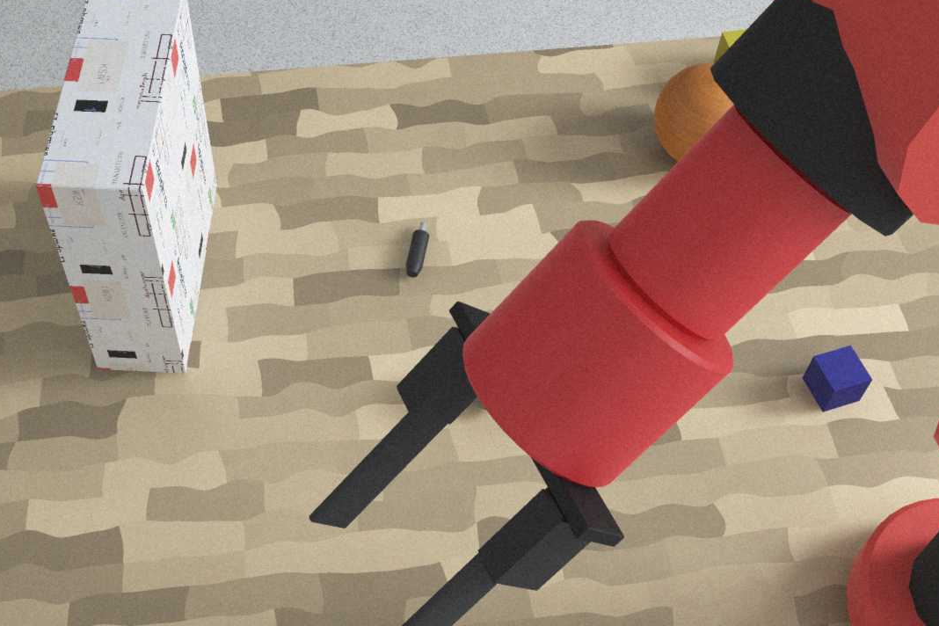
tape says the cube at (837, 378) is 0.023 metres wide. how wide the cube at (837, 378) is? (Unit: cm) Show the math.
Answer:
Physical size = 2.3 cm (from the question)
There's nothing to calculate: the width is 2.3 cm.
